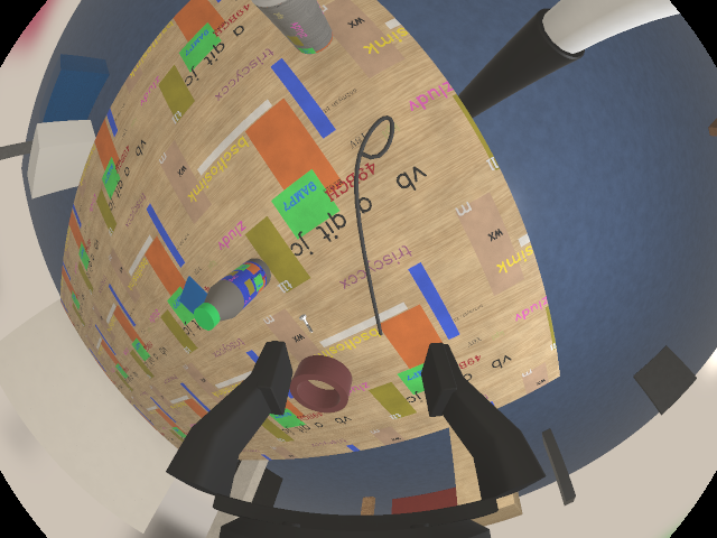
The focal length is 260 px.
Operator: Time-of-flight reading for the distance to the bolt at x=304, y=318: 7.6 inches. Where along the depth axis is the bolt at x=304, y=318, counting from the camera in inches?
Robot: 7.6 inches.
